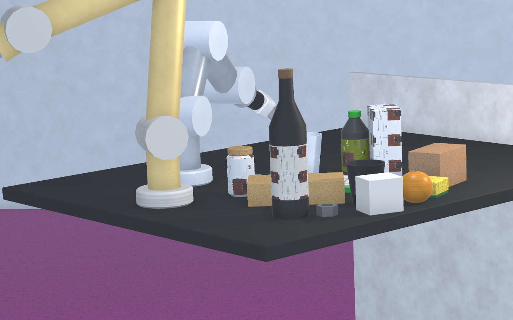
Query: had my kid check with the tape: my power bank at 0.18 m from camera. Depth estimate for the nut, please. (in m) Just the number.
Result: 2.84
